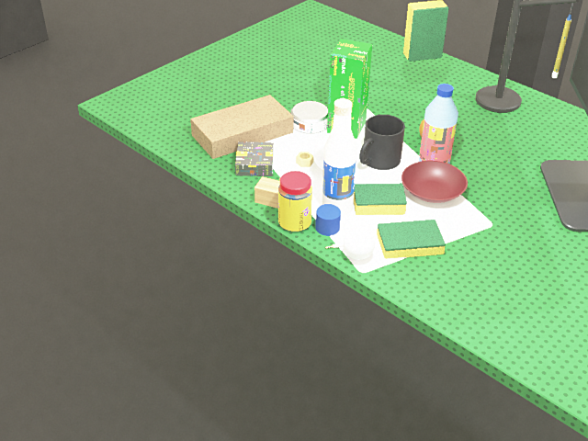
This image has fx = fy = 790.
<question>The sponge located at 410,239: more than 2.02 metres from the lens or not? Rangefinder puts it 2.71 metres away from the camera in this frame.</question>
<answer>yes</answer>
